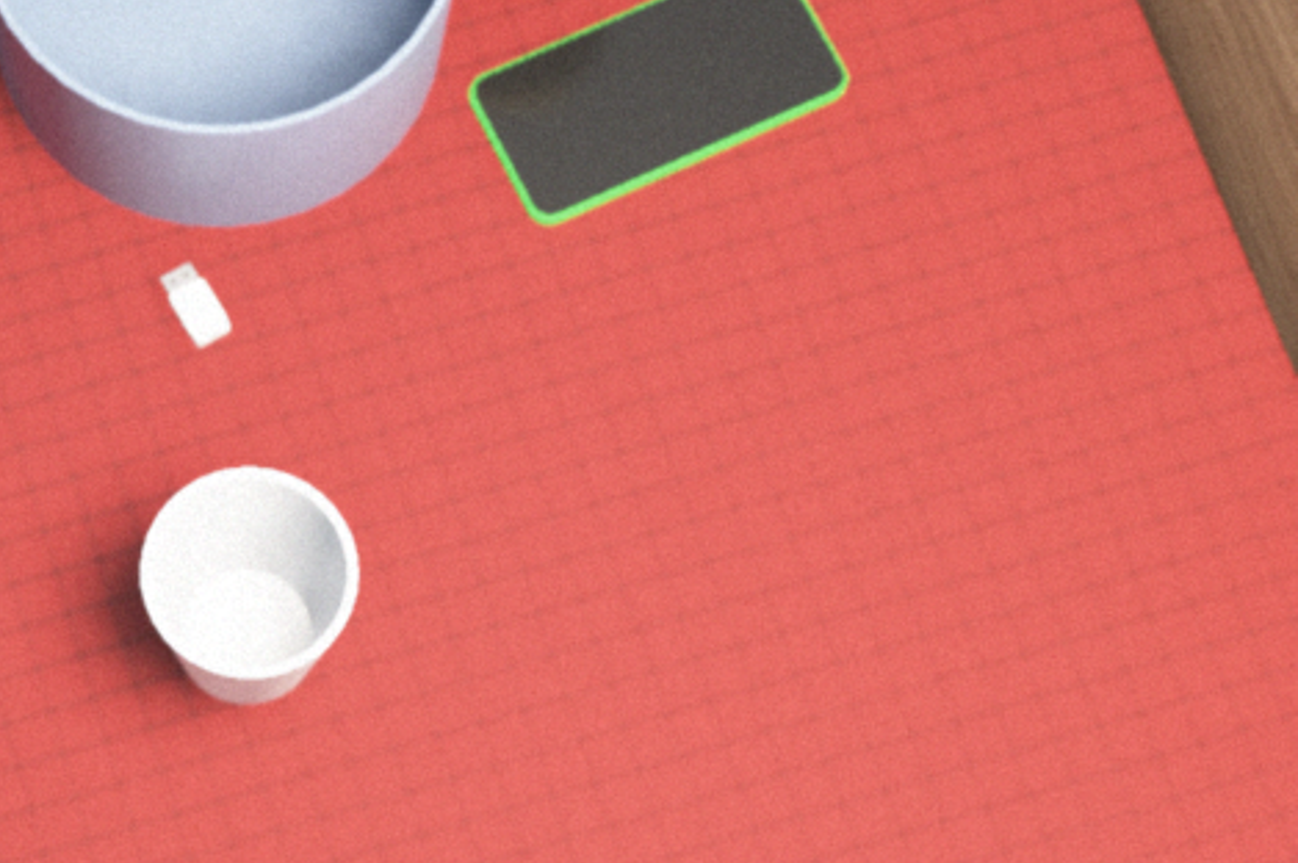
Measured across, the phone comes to 0.07 m.
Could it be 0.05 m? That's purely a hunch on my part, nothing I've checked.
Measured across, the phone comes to 0.07 m.
